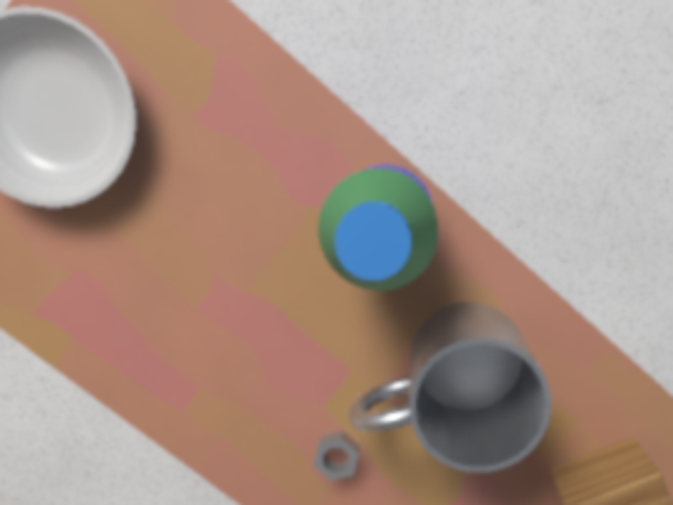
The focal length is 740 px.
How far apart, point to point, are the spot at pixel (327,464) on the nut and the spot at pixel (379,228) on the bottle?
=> 8.3 inches
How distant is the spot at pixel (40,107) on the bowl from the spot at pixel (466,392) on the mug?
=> It comes to 11.4 inches.
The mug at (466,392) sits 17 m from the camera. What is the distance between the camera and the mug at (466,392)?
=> It looks closer to 17.2 inches, so I'd double-check that 17 m.
